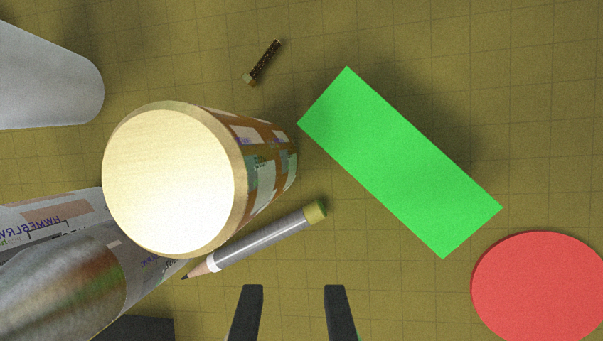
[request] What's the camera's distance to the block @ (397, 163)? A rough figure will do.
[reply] Roughly 16 centimetres.
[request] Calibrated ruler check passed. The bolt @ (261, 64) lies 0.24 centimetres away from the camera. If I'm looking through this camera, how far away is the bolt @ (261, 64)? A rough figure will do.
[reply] About 21 centimetres, going by the photo. Is 0.24 centimetres a typo?
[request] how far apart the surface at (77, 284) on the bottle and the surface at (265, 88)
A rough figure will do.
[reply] Roughly 17 centimetres.
